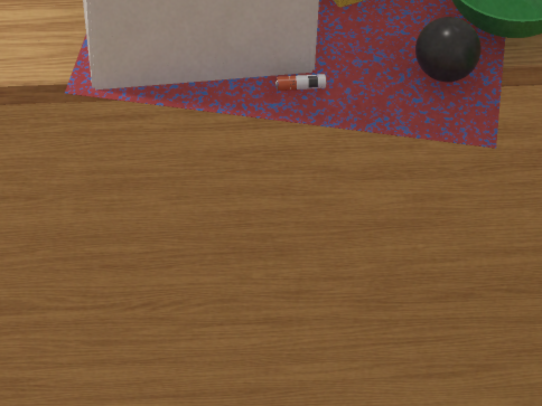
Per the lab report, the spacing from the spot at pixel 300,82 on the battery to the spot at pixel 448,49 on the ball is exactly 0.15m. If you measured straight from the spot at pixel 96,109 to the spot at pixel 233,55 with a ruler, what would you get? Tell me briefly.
It comes to 1.15m.
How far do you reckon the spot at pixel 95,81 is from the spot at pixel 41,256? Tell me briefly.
Straight line: 0.93m.
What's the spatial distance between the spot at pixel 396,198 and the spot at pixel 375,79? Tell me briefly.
0.98m
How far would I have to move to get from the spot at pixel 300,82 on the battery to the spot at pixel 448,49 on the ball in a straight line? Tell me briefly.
It's 0.15m, as stated.
